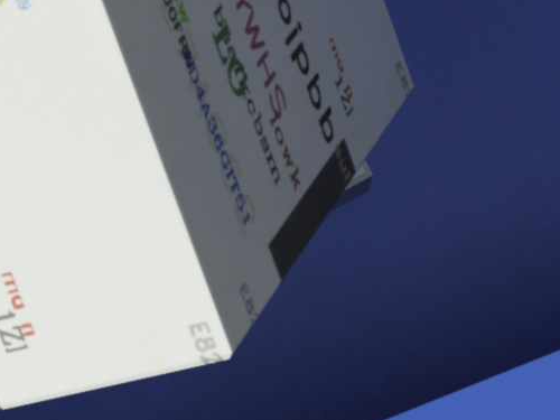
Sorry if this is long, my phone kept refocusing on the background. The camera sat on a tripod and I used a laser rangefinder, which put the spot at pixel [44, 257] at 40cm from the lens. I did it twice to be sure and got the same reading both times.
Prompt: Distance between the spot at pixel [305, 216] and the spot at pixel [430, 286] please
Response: 16.4cm

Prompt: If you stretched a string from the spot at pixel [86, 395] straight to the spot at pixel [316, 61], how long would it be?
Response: 15.8cm

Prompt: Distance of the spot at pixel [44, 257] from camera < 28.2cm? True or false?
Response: false

